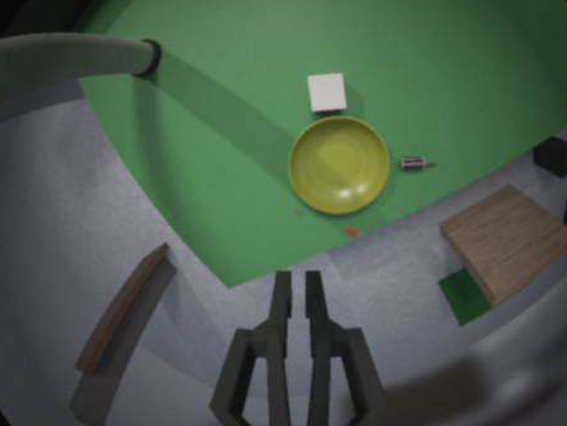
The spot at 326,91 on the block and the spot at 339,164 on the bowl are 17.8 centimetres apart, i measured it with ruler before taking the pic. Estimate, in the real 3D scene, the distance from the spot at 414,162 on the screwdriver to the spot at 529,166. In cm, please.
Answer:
231.6
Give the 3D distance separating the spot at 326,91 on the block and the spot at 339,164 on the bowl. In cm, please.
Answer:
17.8
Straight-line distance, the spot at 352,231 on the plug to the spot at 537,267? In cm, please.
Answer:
147.4
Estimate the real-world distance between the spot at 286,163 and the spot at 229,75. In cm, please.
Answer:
24.8
